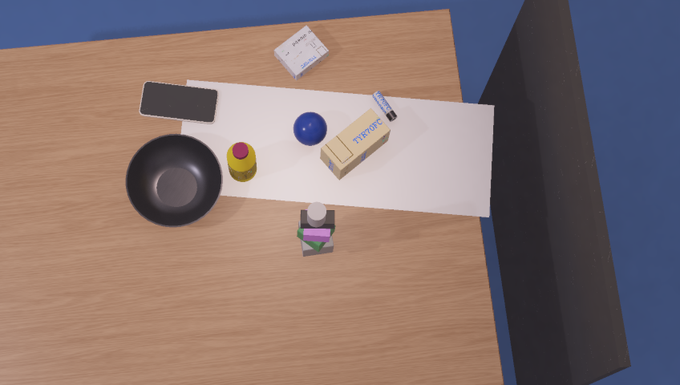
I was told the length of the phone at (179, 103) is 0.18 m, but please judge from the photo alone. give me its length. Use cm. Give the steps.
Distance ~ 244.5 cm
Endpoints: (141, 98), (216, 107)
Apparent size = sqrt((216 - 141)**2 + (107 - 98)**2) = 76 px
Focal length ~ 1230 px
Actual size = distance * apparent size / focal length = 244.5 * 76 / 1230 = 15.1 cm
